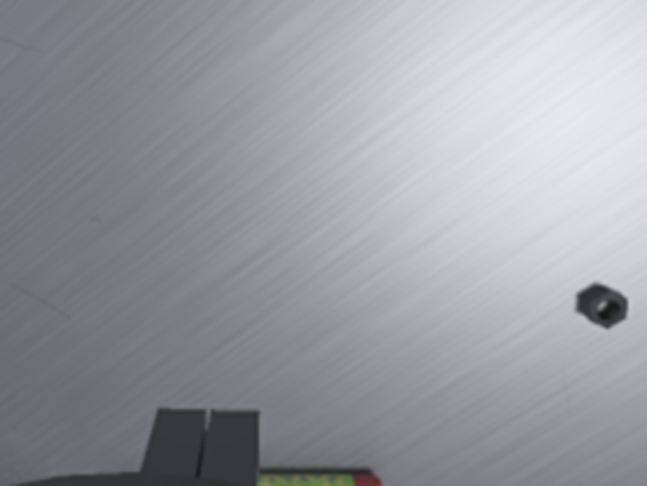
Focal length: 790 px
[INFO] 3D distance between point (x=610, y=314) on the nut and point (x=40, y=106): 8.2 in
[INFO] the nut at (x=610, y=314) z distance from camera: 11.4 in
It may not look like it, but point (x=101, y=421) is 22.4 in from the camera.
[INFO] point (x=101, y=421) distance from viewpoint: 22.4 in
